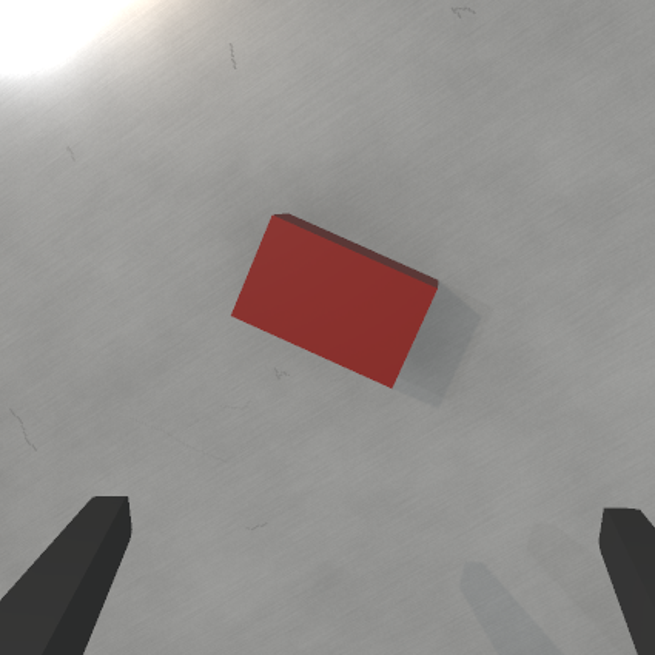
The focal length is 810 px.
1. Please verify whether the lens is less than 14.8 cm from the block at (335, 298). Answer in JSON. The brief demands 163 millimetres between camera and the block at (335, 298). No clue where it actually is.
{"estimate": false}
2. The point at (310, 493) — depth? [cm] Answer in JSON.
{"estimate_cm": 26.1}
